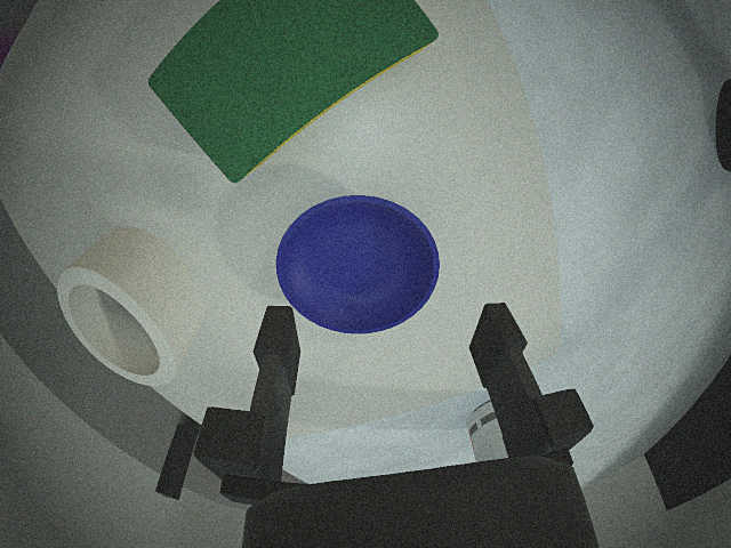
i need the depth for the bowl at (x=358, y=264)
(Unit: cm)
15.8 cm

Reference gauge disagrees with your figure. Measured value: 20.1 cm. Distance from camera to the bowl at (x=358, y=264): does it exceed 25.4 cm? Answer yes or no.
no

